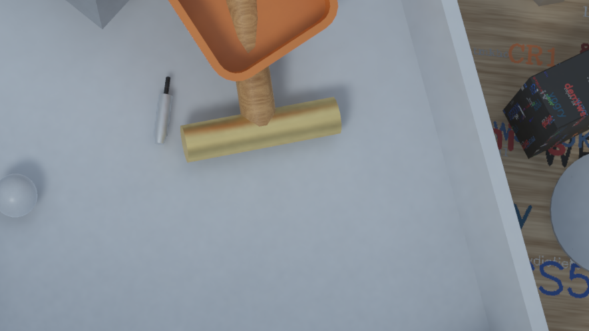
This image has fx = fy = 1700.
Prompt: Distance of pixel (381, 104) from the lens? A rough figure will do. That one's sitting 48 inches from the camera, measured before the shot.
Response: Using the given value, 48 inches.

